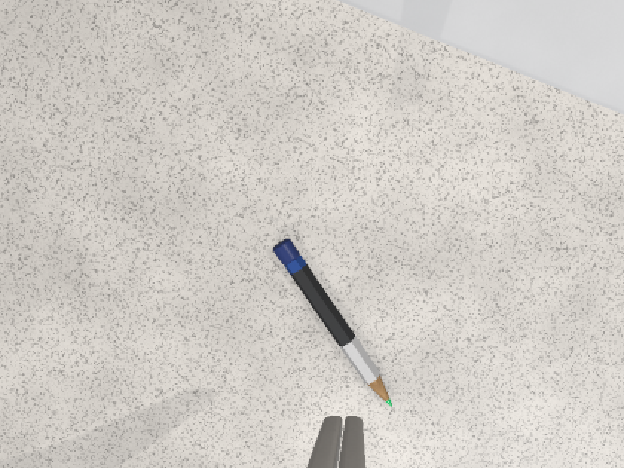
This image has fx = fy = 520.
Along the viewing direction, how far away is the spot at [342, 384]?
Approx. 0.259 meters

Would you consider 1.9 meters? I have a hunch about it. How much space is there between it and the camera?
Approx. 0.259 meters

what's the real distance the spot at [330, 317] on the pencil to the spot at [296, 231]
Approx. 0.043 meters

